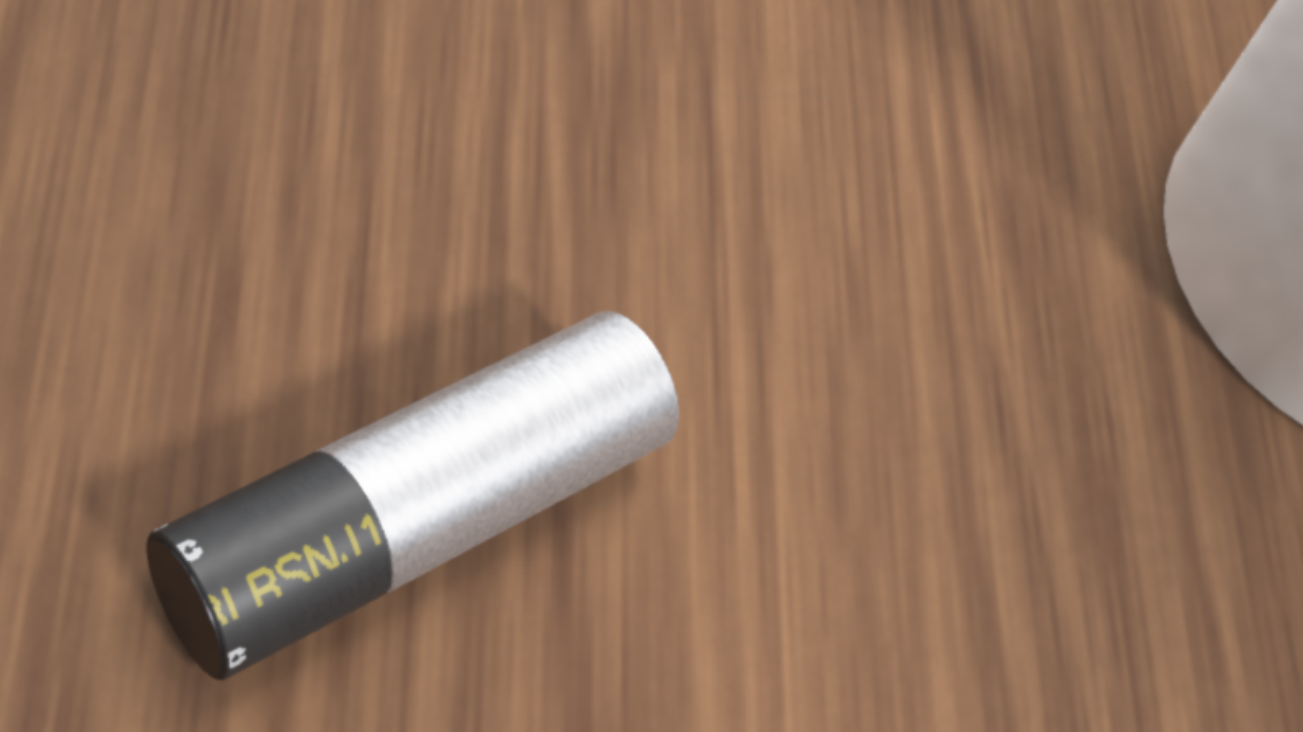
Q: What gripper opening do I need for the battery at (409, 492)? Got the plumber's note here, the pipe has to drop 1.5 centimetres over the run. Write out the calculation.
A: Depth ≈ 18.7 cm
Edge pixels: (380, 419), (450, 558)
Apparent size = √((450 − 380)² + (558 − 419)²) = 156 px
Focal length ≈ 2090 px
Actual size = depth × apparent size ÷ focal length = 18.7 × 156 ÷ 2090 = 1.4 cm
